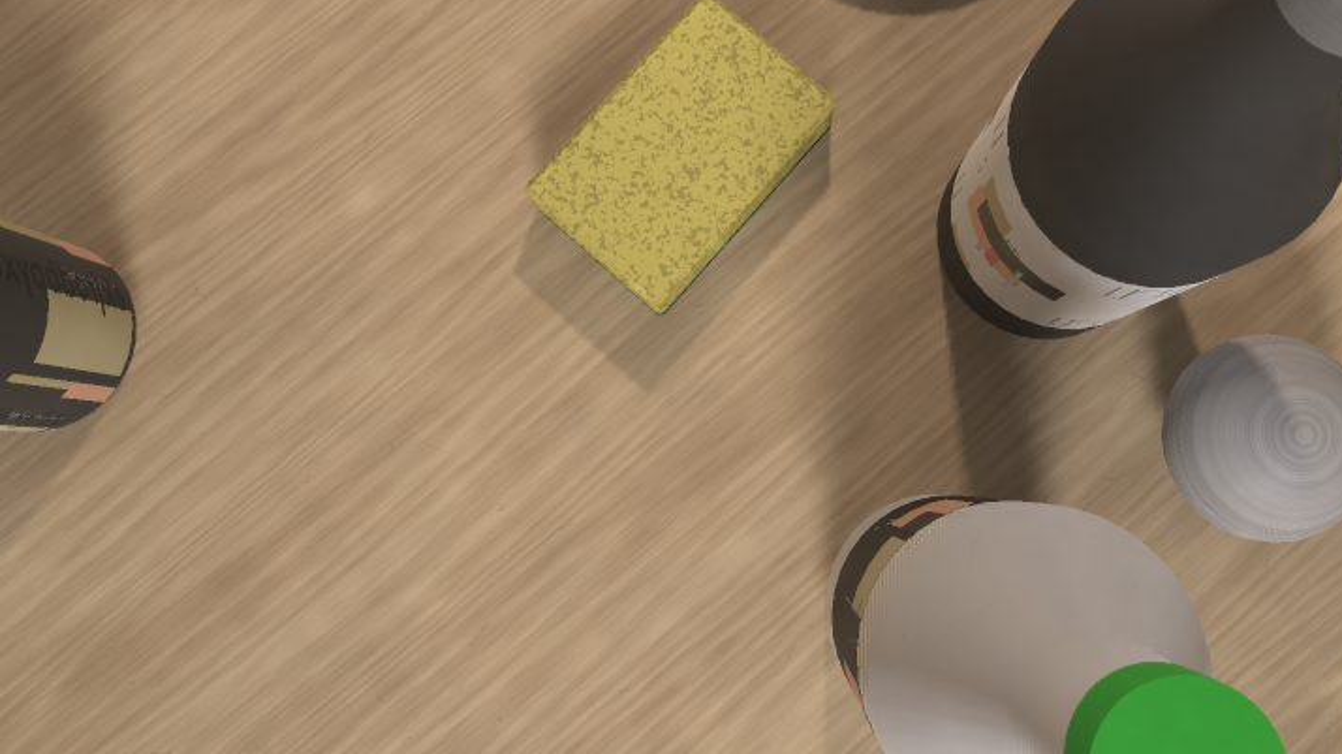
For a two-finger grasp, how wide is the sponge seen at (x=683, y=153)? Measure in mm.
62 millimetres
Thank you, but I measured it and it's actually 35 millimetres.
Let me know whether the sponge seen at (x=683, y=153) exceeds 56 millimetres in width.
no
